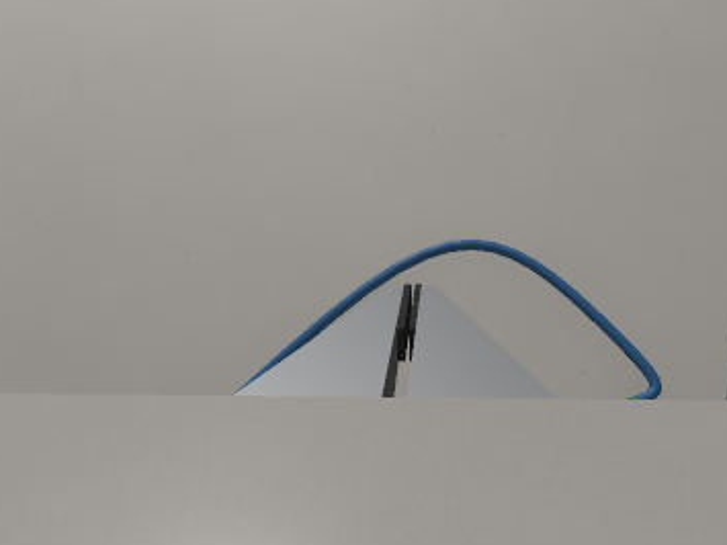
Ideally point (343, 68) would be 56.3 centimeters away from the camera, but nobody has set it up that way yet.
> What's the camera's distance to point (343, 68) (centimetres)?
47.9
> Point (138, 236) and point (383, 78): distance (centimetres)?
20
